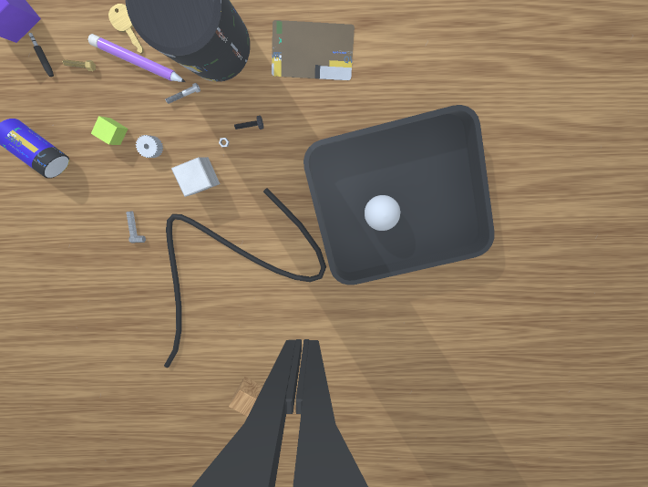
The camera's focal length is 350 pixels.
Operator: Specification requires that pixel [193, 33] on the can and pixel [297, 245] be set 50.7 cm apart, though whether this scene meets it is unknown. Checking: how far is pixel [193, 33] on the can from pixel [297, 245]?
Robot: 23.6 cm
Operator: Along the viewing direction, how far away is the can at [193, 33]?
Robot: 26.8 cm
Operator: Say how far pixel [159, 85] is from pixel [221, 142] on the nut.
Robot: 8.8 cm
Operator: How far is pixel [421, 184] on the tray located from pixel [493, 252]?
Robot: 12.4 cm
